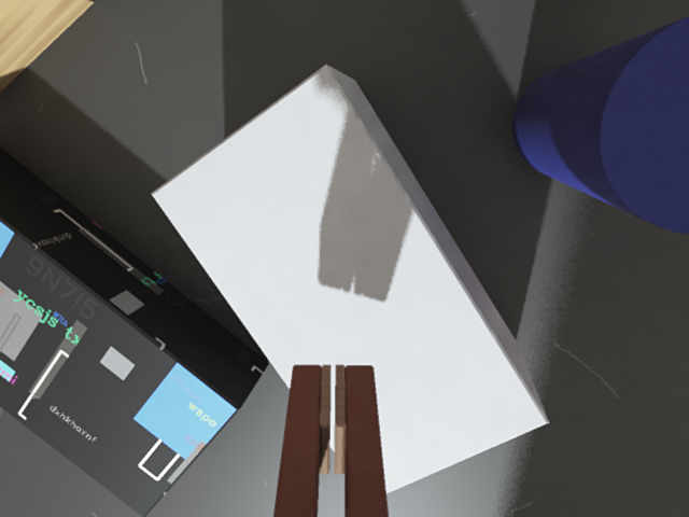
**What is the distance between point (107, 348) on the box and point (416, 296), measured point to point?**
9.9 centimetres

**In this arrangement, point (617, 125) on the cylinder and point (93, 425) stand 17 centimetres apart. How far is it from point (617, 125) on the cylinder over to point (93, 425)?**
17 centimetres

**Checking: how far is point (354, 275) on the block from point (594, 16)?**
10 centimetres

